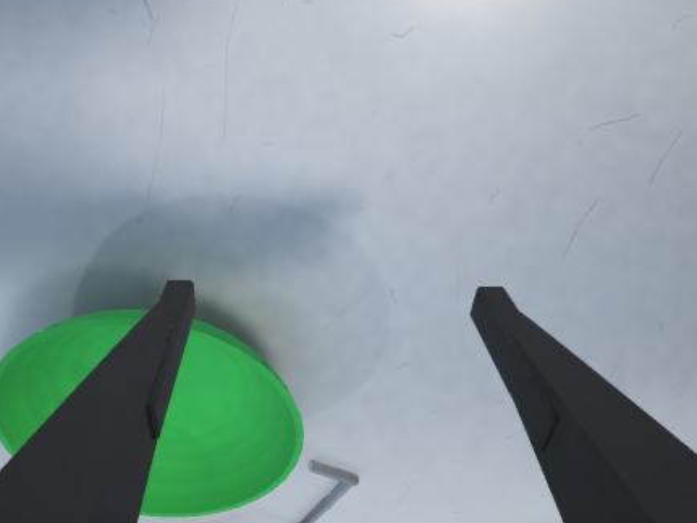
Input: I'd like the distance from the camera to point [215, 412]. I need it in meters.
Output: 0.215 metres.
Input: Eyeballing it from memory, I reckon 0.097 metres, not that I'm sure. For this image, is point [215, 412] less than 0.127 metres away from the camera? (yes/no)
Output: No.
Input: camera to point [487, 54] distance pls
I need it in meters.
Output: 0.136 metres.
